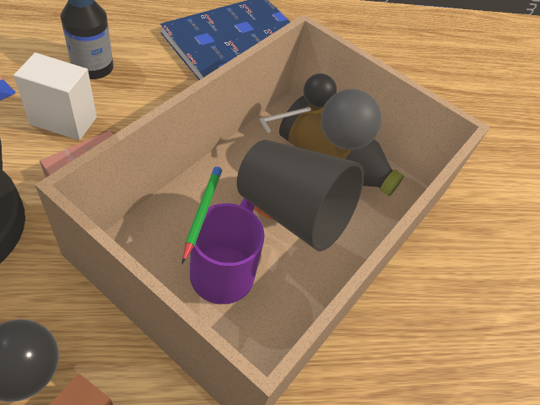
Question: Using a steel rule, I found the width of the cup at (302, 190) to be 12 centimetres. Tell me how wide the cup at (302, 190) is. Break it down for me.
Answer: Physical size ≈ 12.0 cm (from the question)
No estimate is needed, so the answer is 12.0 cm.
